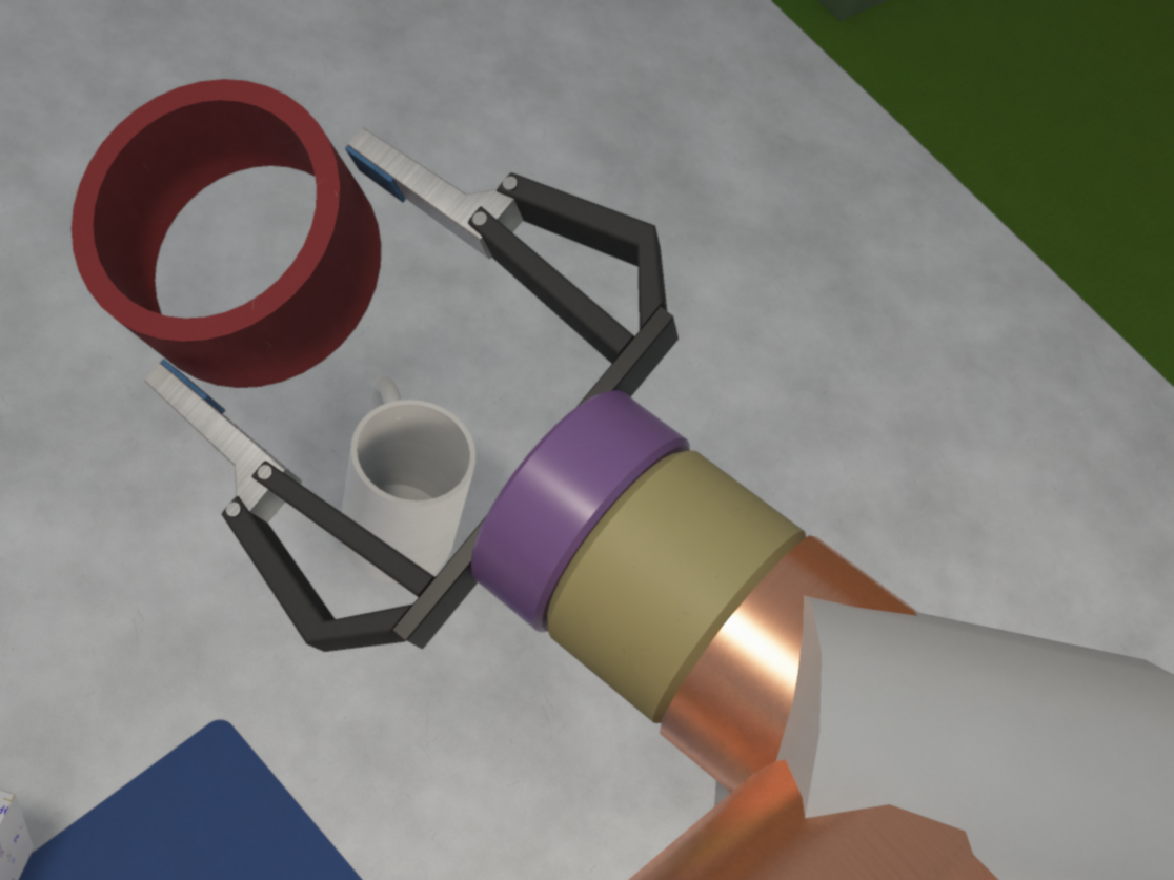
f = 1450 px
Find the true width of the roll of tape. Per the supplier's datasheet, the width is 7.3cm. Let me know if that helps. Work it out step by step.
Actual size = 7.3 cm (as stated)
No estimate is needed, so the answer is 7.3 cm.
